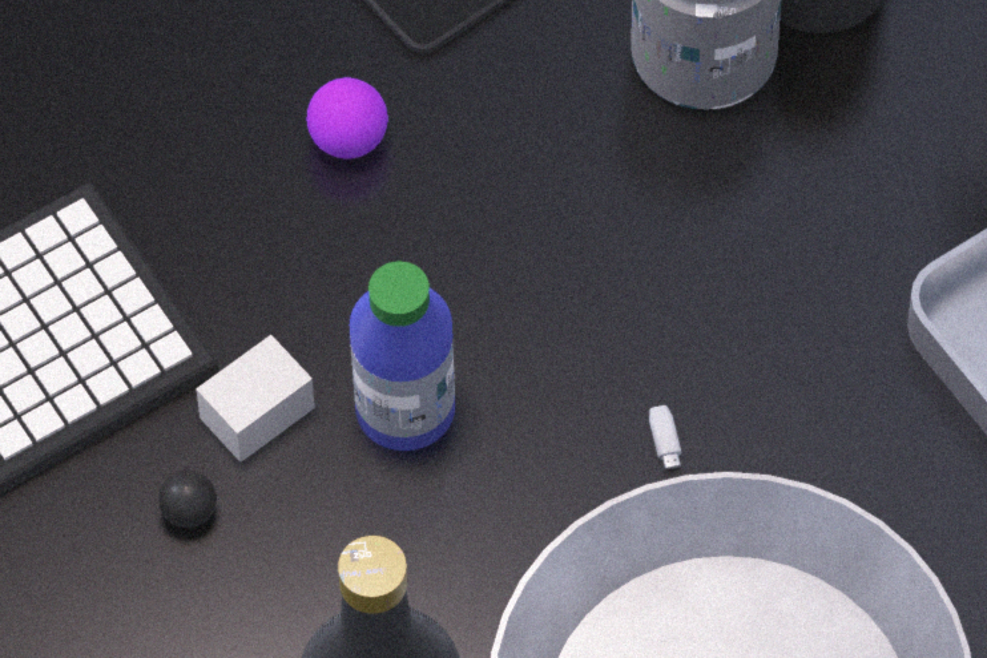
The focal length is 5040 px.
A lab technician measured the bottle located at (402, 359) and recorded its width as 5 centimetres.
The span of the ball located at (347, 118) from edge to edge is 4 centimetres.
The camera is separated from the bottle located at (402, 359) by 248 centimetres.
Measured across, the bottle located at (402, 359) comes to 5 centimetres.
